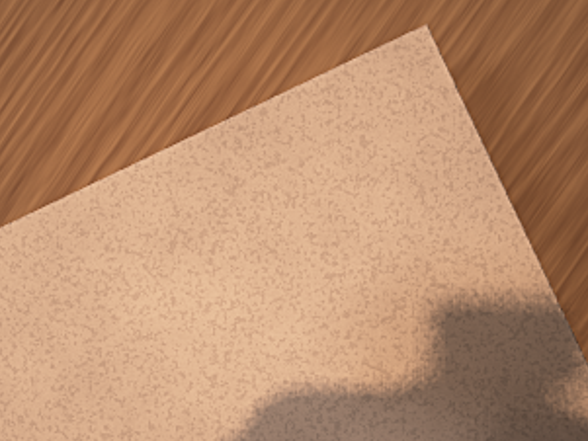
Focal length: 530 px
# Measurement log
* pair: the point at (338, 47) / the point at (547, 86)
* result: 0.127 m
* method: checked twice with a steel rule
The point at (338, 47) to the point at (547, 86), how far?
0.127 m

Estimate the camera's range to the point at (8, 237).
Approx. 0.228 m

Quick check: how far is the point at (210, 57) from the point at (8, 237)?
Approx. 0.168 m

